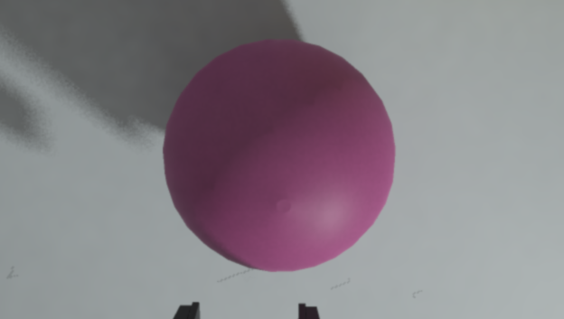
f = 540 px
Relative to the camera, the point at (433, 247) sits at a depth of 18 centimetres.
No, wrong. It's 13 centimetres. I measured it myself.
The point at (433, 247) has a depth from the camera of 13 centimetres.
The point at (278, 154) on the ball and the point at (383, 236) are 5.9 centimetres apart.
